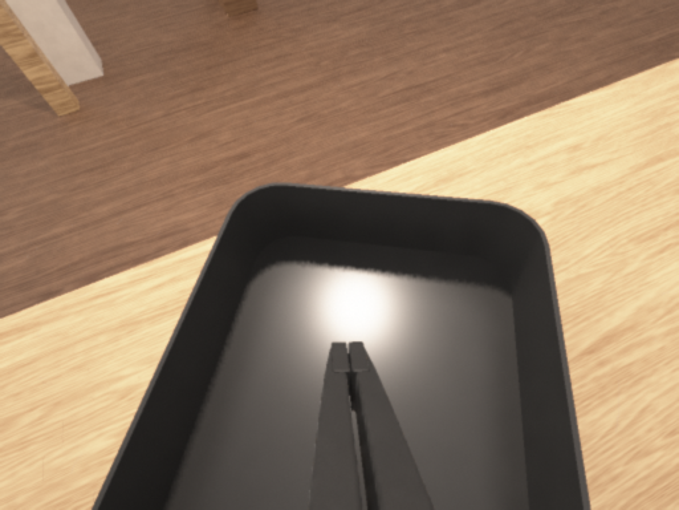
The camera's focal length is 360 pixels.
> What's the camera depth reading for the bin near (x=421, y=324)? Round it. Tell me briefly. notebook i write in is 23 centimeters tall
Close to 28 centimeters.
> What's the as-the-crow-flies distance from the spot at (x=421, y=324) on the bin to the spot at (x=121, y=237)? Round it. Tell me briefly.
I'd say 137 centimeters.
